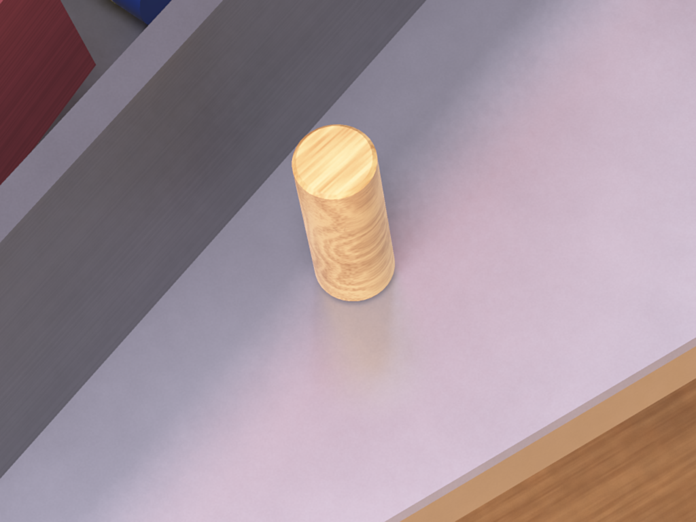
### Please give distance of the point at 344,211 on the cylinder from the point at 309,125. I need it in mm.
I get 95 mm.

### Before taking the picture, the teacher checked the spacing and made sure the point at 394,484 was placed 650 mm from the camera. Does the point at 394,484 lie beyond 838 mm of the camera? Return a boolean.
False

